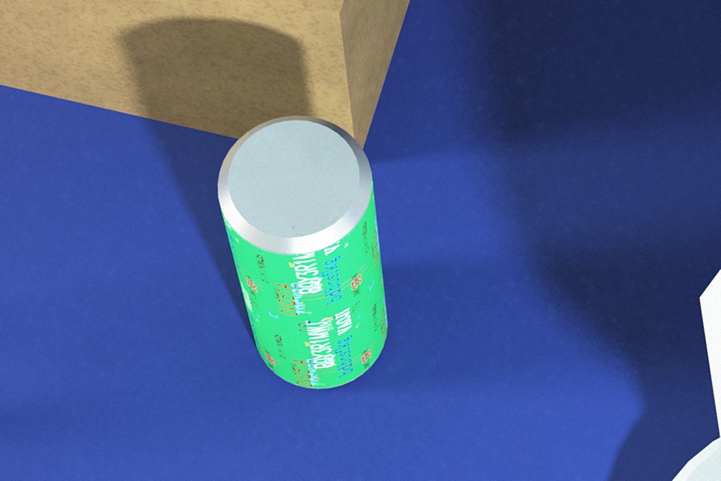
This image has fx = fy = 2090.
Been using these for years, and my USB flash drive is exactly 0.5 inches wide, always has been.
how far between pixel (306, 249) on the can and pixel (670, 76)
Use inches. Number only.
9.3
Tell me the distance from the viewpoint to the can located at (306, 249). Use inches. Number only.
27.8
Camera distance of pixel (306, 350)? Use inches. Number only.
30.8
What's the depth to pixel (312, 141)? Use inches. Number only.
28.3
